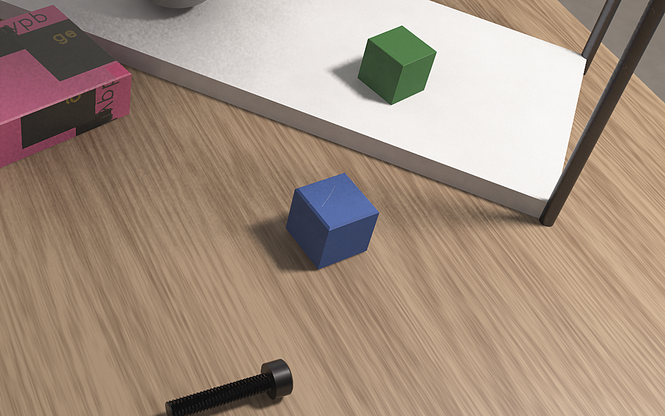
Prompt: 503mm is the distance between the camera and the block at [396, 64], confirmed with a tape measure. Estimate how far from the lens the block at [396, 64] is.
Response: 503mm

